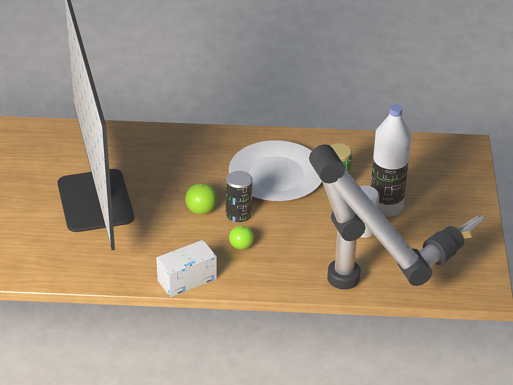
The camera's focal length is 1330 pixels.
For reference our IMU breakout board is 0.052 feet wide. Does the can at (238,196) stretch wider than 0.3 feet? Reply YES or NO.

NO

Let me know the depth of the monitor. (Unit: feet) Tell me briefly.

Around 10.2 feet.

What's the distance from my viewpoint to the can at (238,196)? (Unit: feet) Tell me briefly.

Roughly 10.8 feet.

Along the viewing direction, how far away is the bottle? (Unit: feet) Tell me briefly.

Somewhere near 10.7 feet.

